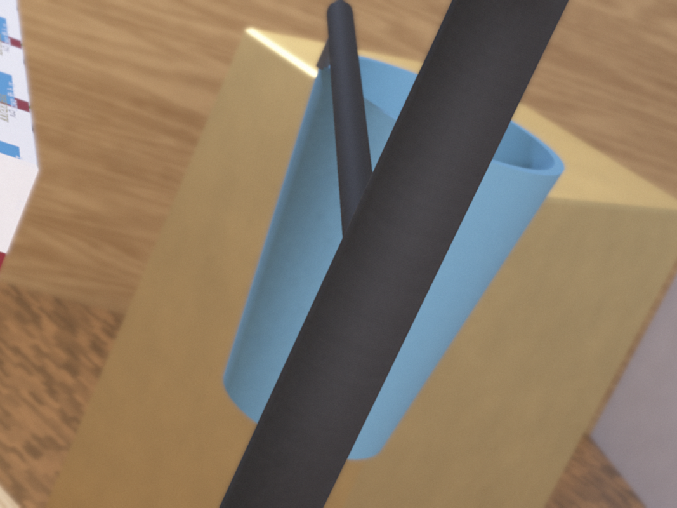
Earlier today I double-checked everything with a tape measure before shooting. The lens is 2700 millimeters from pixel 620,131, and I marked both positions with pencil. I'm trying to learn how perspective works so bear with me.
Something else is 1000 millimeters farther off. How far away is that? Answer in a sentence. It works out to 3700 millimeters.
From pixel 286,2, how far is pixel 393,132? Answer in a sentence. It comes to 2257 millimeters.
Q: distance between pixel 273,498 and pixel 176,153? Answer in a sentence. I get 2292 millimeters.
